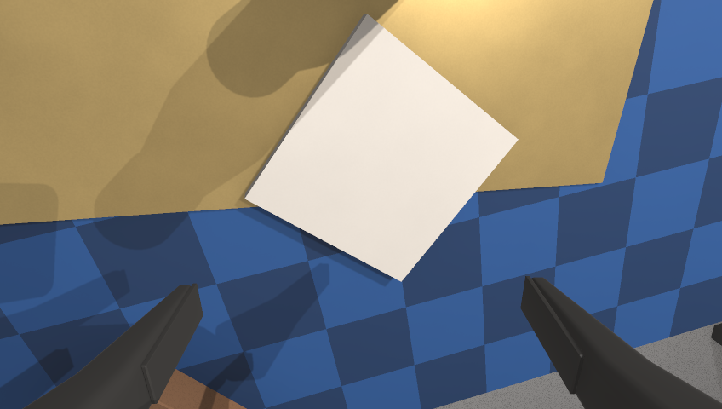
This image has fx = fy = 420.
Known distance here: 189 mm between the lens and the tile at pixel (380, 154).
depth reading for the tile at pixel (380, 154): 189 mm.
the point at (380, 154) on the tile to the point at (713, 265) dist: 247 mm.
